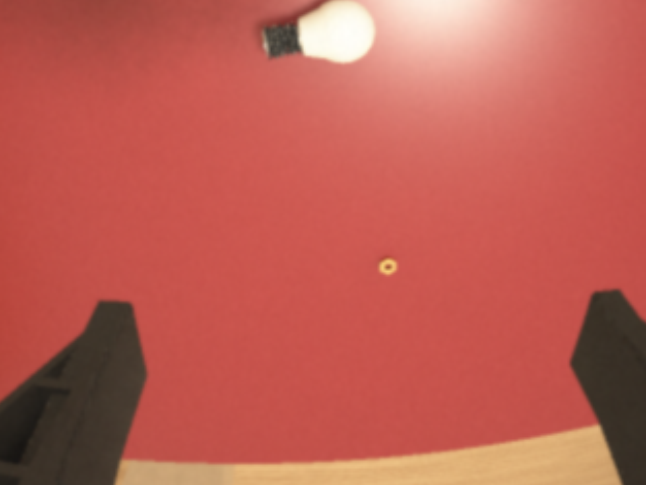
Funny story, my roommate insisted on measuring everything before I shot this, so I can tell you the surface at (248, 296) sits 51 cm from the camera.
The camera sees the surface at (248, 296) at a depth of 51 cm.
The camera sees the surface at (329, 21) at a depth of 35 cm.
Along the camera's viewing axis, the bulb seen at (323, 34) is 35 cm out.
